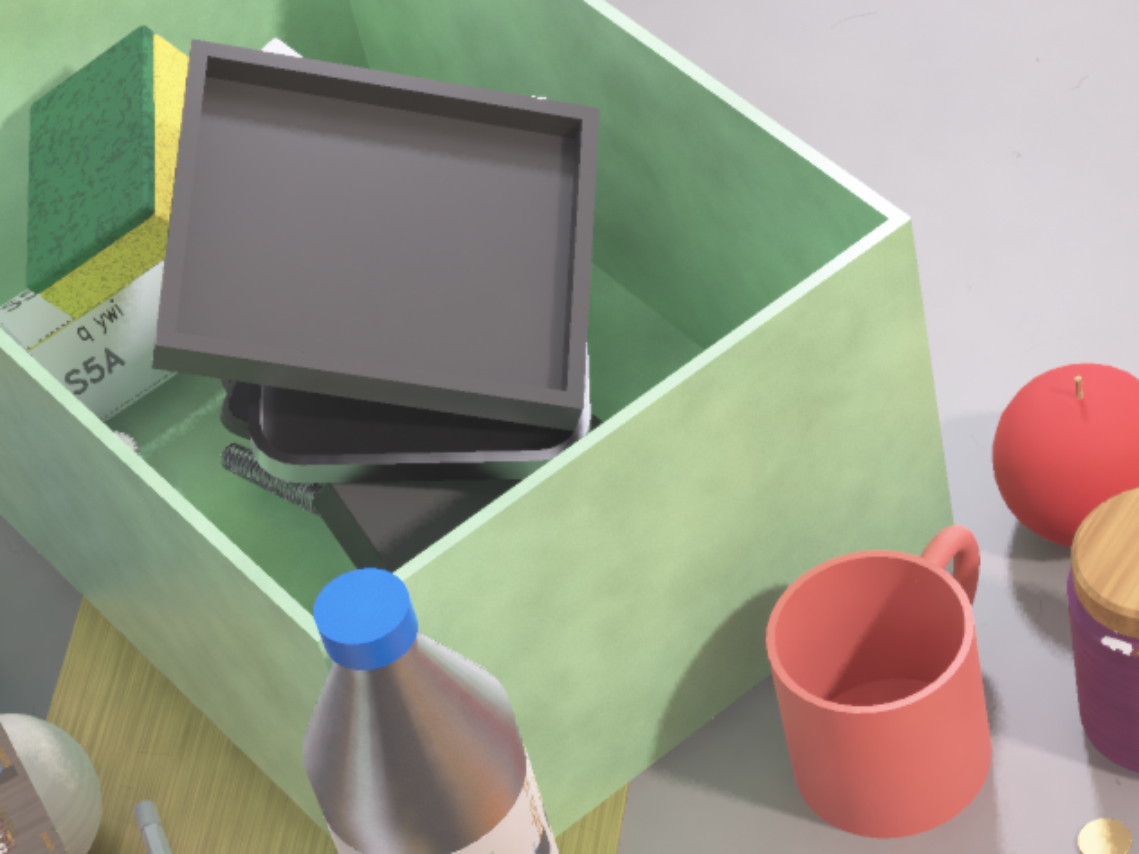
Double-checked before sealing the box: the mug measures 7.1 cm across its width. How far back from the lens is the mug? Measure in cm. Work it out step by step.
Real size = 7.1 cm (as stated)
Endpoints: (778, 690), (981, 678)
Apparent size = √((981 - 778)² + (690 - 678)²) = 203 px
Focal length ≈ 3420 px
Distance from the camera = focal length · real size / apparent size = 3420 · 7.1 / 203 = 119.6 cm
